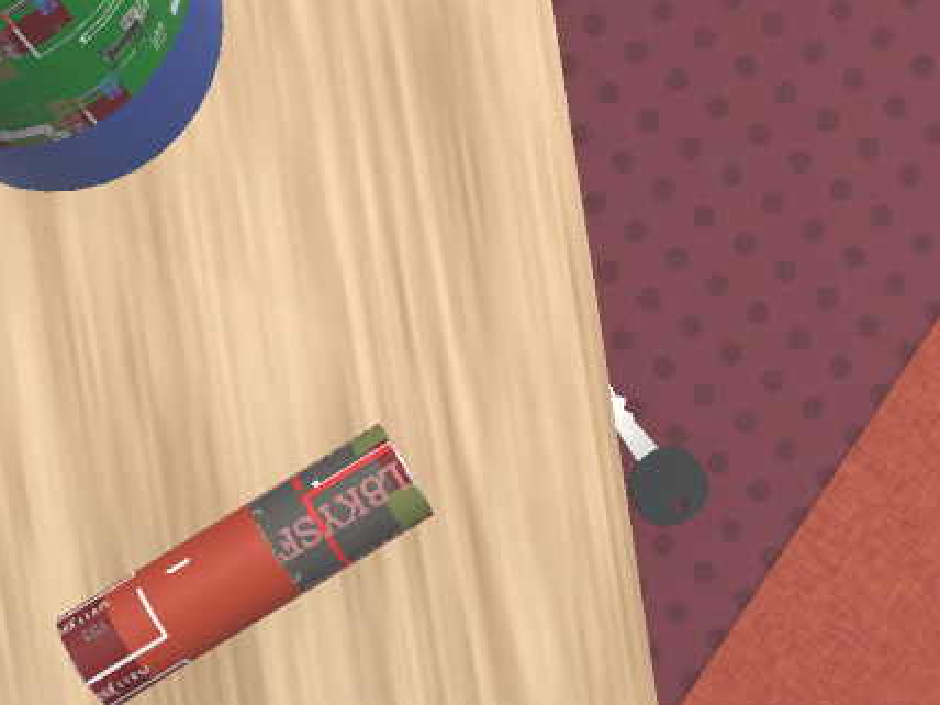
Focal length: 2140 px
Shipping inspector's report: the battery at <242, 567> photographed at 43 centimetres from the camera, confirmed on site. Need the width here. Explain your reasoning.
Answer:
Distance from the camera = 43.0 cm (given)
Endpoints: (213, 523), (268, 613)
Size in pixels = √((268 - 213)² + (613 - 523)²) = 105 px
Physical size = distance from the camera × size in pixels / focal length = 43.0 × 105 / 2140 = 2.1 cm
